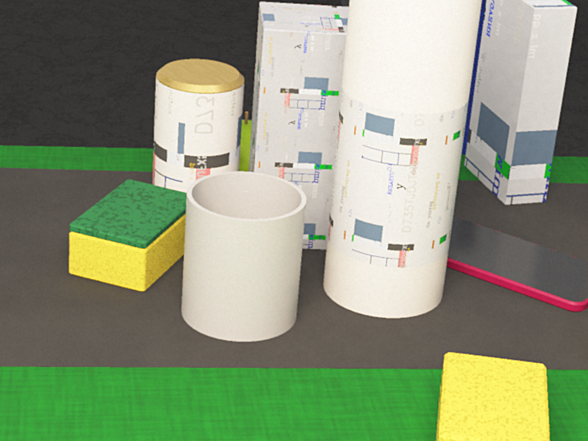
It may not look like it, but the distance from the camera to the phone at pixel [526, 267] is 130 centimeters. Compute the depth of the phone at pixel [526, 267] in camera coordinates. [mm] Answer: 1300 millimetres
